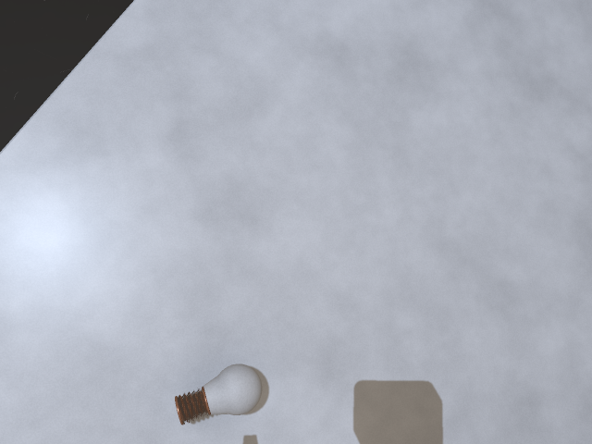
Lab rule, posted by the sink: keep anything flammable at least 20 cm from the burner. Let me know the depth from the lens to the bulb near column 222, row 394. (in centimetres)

~25.5 cm

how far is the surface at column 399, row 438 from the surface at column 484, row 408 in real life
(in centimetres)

~6.6 cm

